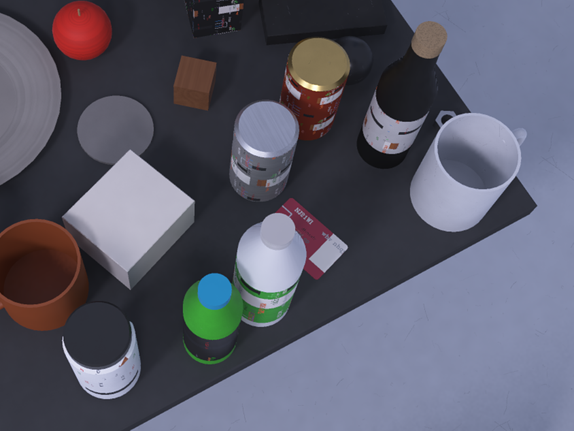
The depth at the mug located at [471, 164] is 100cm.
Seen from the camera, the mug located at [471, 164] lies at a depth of 100cm.
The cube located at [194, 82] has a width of 4.1cm.
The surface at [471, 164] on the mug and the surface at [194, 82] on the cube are 31cm apart.
